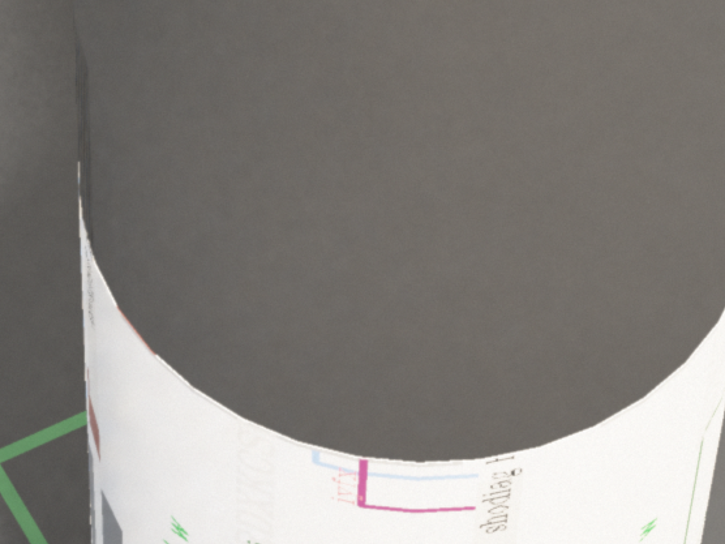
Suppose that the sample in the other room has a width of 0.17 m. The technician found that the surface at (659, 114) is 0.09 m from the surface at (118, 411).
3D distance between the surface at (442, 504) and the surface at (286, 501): 0.02 m
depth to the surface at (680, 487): 0.54 m
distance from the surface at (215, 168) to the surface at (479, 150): 0.03 m
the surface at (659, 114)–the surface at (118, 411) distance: 0.09 m
